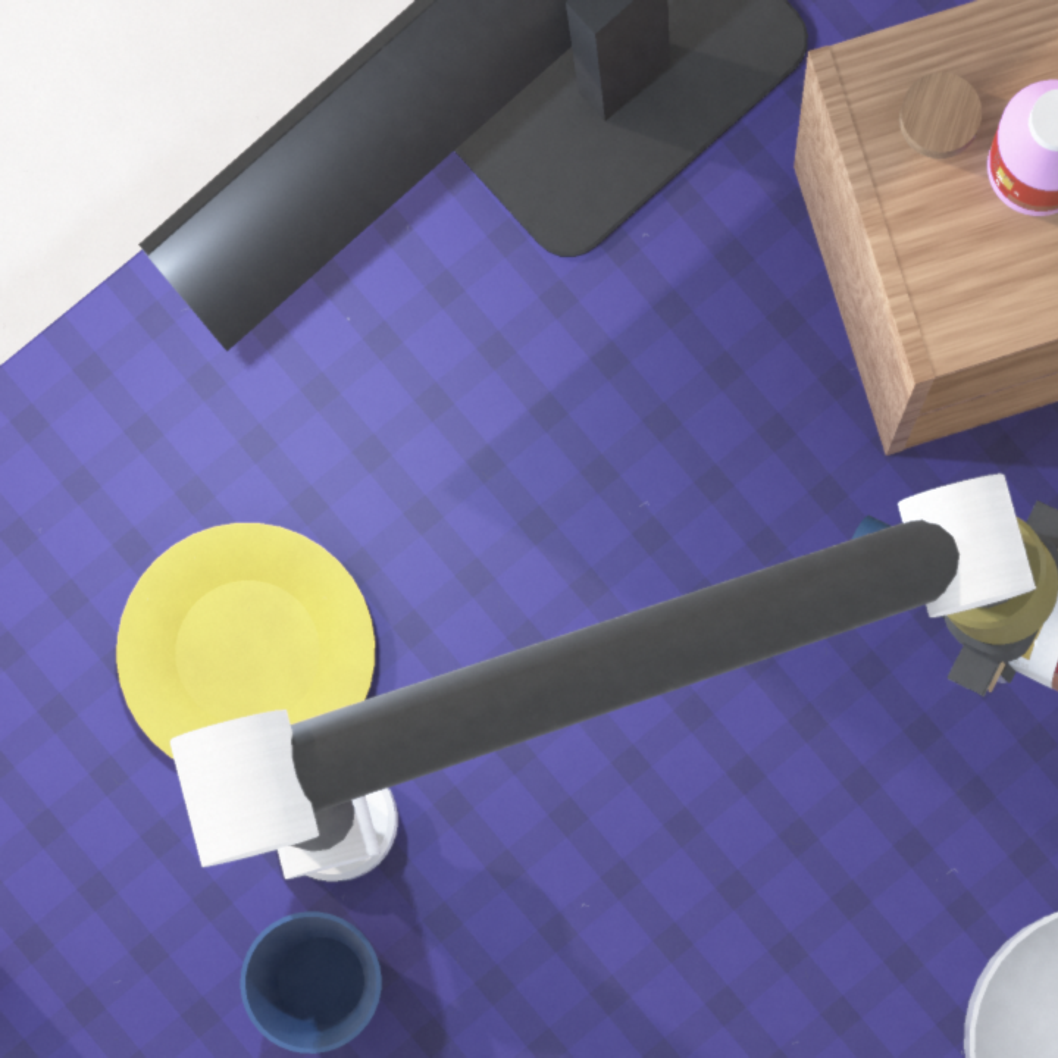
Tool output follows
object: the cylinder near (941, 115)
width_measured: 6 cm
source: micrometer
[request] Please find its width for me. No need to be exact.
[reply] 6 cm
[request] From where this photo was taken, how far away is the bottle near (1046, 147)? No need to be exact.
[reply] 307 cm
